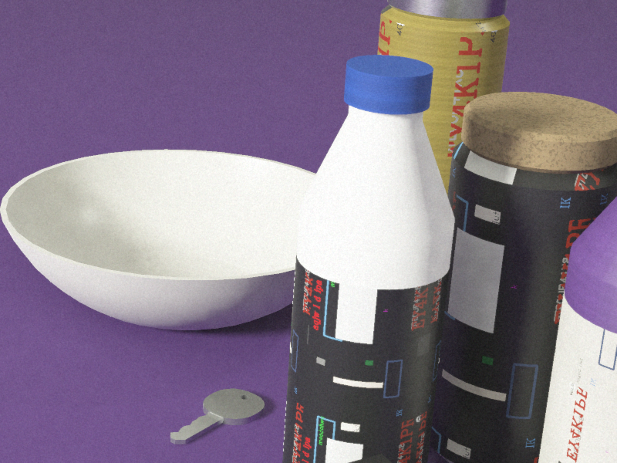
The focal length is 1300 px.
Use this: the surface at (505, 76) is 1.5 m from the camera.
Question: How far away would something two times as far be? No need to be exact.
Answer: 3 m.

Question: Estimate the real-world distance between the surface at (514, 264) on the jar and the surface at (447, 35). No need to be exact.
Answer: 0.33 m.

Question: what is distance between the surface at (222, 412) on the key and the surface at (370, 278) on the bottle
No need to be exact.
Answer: 0.19 m.

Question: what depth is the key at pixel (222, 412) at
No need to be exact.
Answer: 0.73 m.

